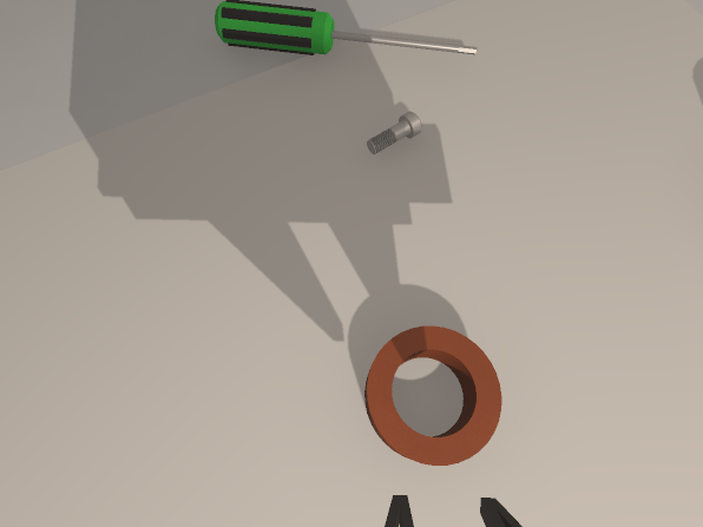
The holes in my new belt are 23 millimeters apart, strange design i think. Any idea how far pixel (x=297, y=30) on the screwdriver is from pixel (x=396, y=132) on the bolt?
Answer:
Straight line: 80 millimeters.
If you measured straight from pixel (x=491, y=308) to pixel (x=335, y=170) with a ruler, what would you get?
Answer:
It's about 102 millimeters.
